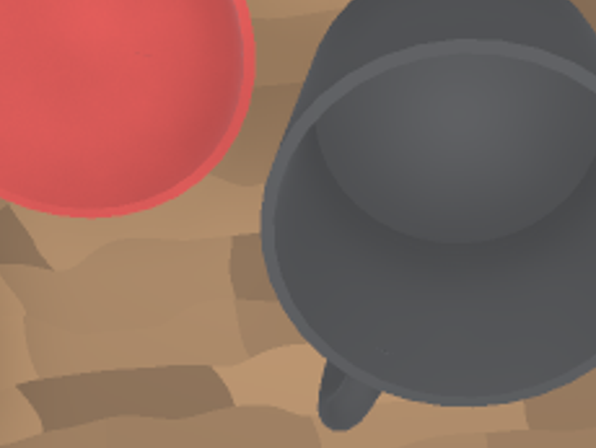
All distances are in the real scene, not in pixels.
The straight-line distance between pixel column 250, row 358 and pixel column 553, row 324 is 12.3 centimeters.
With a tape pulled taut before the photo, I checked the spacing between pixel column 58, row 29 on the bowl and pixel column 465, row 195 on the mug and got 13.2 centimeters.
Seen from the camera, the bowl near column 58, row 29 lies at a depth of 27.9 centimeters.
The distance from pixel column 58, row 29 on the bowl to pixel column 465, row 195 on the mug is 13.2 centimeters.
